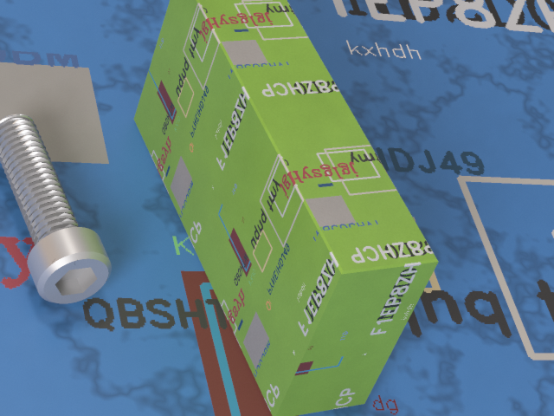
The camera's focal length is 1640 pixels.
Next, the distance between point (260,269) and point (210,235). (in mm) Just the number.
46
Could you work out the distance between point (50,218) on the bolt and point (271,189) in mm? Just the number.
94
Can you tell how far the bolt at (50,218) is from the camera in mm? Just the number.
661
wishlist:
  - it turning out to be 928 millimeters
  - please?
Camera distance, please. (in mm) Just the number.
661
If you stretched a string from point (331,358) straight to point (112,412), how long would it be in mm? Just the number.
87
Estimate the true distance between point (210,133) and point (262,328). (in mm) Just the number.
86
